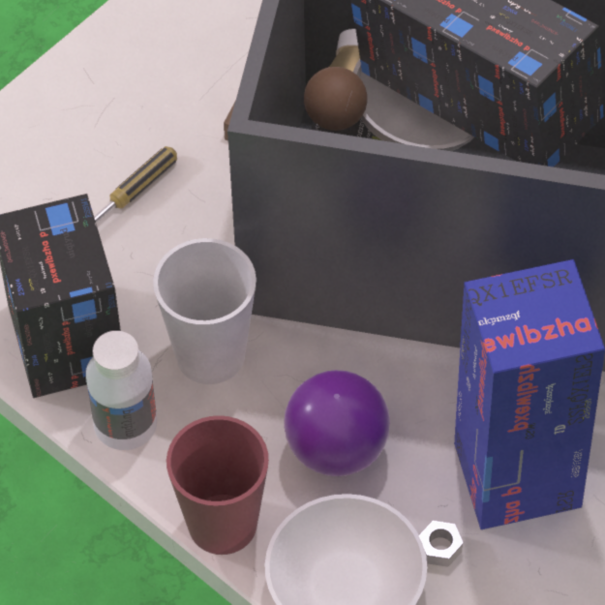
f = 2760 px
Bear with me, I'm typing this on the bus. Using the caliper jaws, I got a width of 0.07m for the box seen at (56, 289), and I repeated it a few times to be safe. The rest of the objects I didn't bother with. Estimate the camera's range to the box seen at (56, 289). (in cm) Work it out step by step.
True size ≈ 7.0 cm, as given
Endpoints: (8, 308), (112, 282)
Size in the image = sqrt((112 - 8)^2 + (308 - 282)^2) = 107 px
Distance from the camera = focal length * true size / size in the image = 2760 * 7.0 / 107 = 180.6 cm
